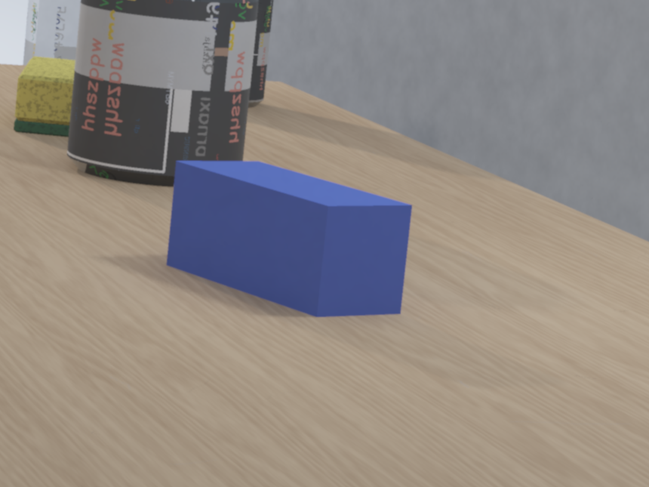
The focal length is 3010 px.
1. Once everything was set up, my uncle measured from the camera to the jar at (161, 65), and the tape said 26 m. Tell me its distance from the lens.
Roughly 1.388 m. The 26 m figure must have the wrong number or unit.
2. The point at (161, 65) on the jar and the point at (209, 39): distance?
I get 0.025 m.
